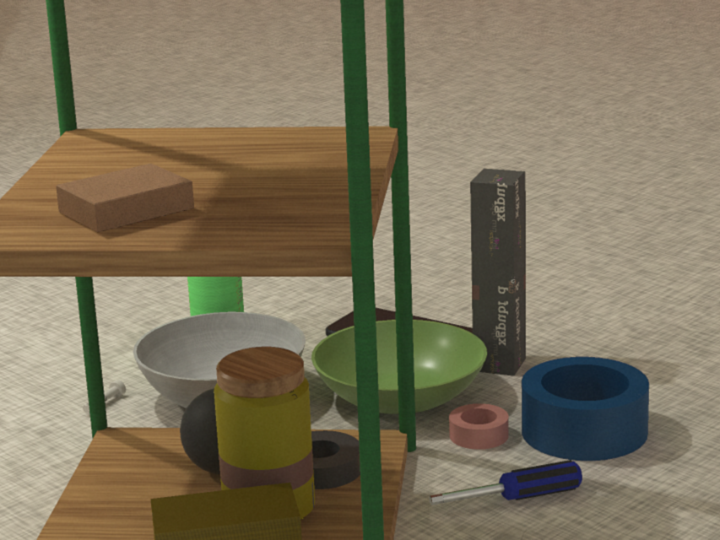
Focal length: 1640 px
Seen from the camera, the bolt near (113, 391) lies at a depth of 1.5 meters.
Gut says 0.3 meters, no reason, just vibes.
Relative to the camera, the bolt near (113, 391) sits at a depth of 1.5 meters.
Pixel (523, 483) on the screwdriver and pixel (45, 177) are 0.4 meters apart.
